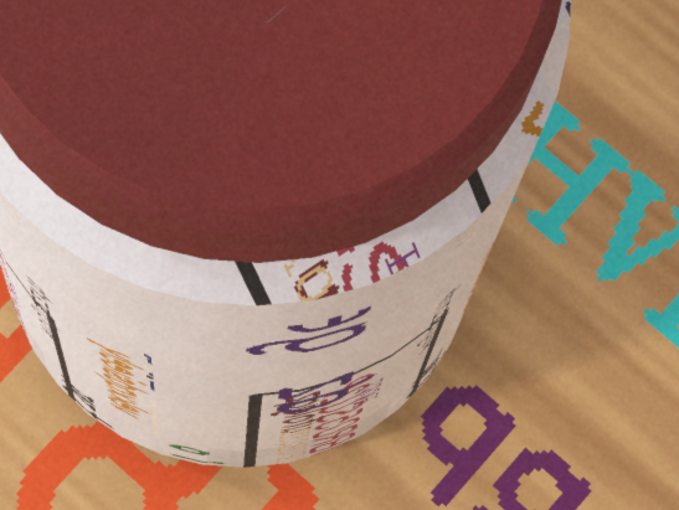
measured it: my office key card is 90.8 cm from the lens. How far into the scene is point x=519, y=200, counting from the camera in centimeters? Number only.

37

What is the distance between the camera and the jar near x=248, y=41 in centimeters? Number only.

24.3

